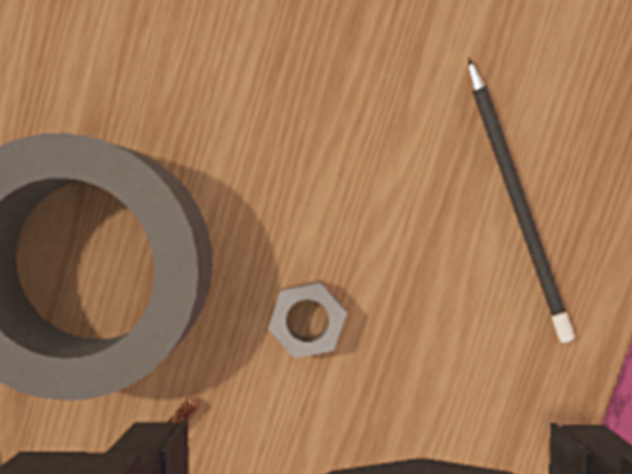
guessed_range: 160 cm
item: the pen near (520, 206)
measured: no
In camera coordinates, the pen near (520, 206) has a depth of 36.2 cm.
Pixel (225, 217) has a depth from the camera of 36.9 cm.
